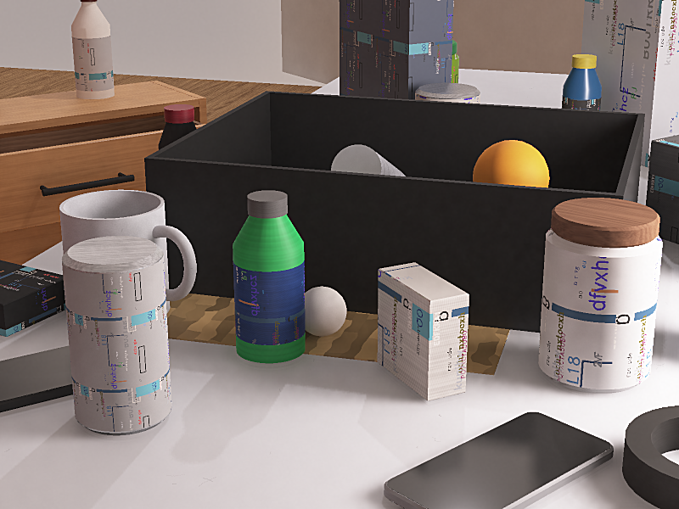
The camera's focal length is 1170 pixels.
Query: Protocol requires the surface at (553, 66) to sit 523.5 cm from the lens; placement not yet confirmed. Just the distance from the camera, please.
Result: 462.3 cm.
